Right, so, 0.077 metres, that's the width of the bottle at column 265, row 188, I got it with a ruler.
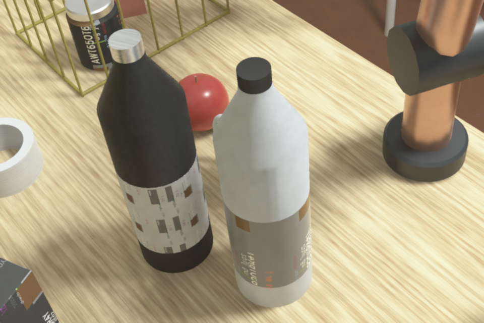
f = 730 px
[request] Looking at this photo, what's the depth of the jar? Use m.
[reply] 0.961 metres.
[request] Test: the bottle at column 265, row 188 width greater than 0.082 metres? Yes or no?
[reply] No.
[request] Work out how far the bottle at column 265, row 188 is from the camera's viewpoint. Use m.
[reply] 0.604 metres.
